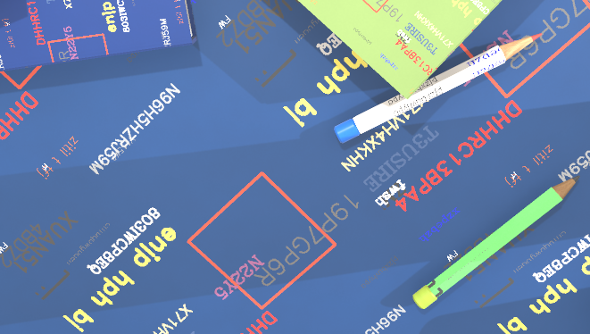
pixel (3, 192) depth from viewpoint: 38.7 cm
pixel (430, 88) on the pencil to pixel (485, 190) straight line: 7 cm
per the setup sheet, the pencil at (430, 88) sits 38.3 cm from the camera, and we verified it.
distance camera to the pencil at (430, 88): 38.3 cm
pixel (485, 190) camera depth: 41.2 cm
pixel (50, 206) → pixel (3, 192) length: 2.9 cm
